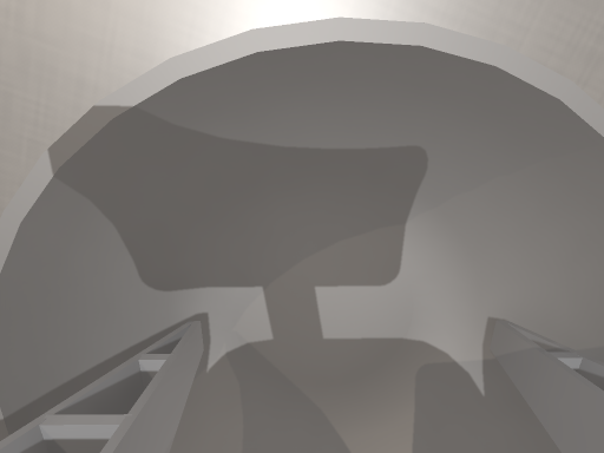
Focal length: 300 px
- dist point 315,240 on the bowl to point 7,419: 8 centimeters
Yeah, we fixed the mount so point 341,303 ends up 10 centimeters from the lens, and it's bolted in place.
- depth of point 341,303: 10 centimeters
